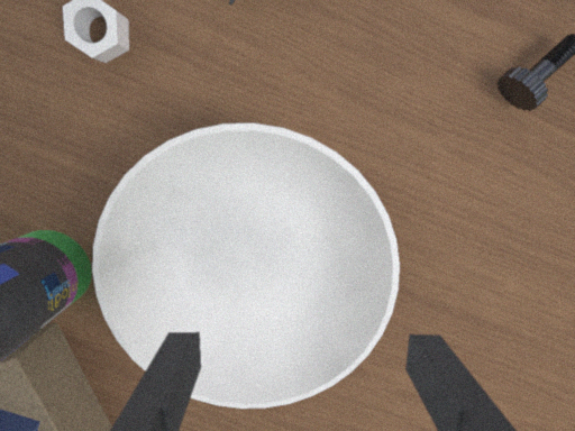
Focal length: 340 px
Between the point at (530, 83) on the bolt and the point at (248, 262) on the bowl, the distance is 6.9 inches.
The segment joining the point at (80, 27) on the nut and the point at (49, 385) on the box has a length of 7.9 inches.
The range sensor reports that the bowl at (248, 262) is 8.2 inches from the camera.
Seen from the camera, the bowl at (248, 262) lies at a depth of 8.2 inches.
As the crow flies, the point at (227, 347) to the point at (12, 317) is 4.2 inches.
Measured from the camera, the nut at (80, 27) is 6.8 inches away.
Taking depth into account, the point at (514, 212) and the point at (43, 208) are 11.1 inches apart.
